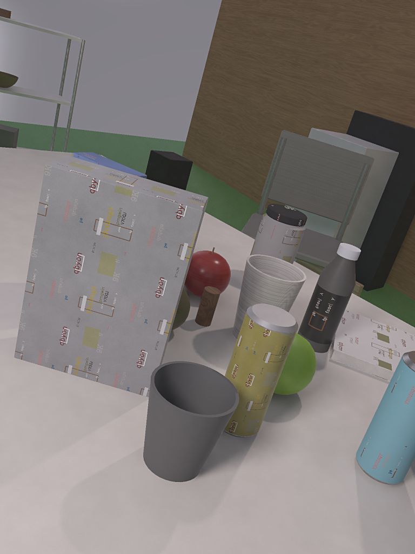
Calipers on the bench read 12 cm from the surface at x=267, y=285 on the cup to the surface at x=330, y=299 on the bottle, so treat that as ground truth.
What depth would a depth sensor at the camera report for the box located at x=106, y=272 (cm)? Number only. 59.3
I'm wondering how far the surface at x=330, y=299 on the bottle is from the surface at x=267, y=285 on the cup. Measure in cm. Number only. 12
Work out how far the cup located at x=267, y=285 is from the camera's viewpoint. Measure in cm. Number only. 78.1
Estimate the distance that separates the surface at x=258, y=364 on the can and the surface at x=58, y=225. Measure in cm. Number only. 25.9
